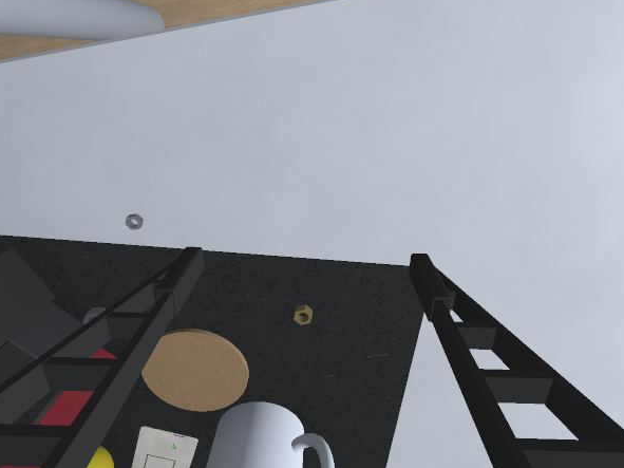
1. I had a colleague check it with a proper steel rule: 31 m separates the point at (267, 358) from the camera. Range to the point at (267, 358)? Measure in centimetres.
I think there's been a mix-up: it looks like 31.3 centimeters, not 31 m.
